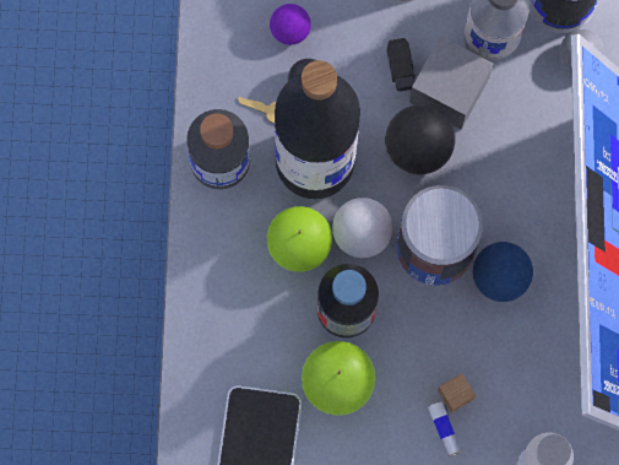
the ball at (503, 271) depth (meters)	2.36
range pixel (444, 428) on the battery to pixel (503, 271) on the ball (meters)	0.16
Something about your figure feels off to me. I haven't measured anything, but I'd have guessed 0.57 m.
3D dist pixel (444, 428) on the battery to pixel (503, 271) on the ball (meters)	0.16
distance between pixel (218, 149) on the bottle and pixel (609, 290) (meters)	0.38
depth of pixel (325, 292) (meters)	2.31
